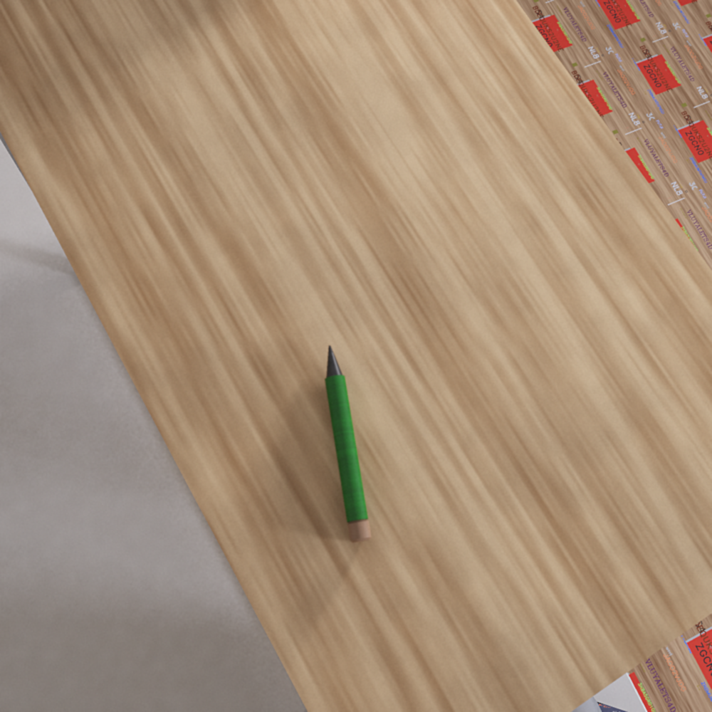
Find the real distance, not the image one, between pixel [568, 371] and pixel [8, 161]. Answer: Around 711mm
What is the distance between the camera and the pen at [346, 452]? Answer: Around 342mm
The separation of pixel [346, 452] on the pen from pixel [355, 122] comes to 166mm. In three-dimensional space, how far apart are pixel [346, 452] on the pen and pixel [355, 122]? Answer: 166mm
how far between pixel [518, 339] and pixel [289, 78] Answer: Around 172mm
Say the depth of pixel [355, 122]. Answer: Around 398mm
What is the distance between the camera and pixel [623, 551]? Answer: Around 350mm
